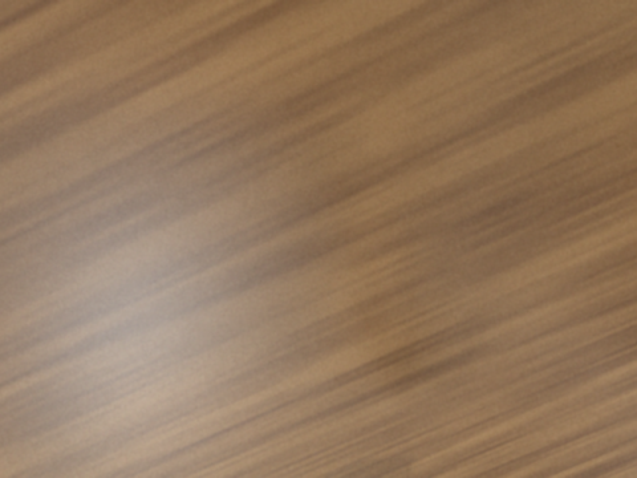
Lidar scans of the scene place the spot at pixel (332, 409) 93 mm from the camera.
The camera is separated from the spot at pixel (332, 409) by 93 mm.
